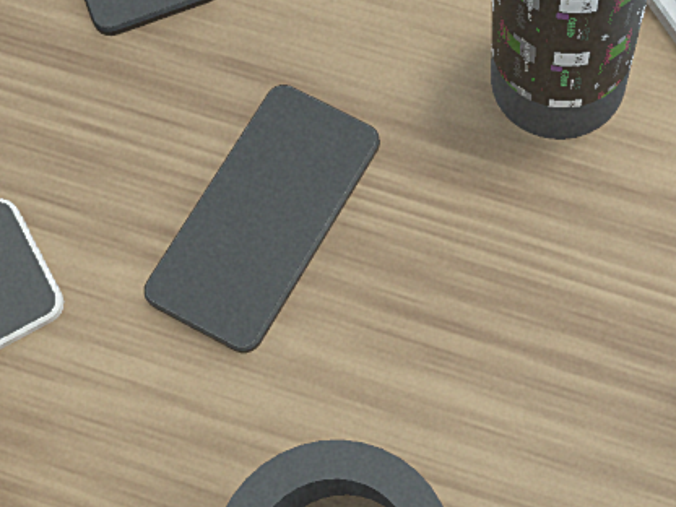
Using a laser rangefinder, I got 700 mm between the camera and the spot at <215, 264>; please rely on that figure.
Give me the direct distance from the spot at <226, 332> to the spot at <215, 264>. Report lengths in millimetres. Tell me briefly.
The distance from the spot at <226, 332> to the spot at <215, 264> is 38 mm.
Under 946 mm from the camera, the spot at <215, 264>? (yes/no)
Yes
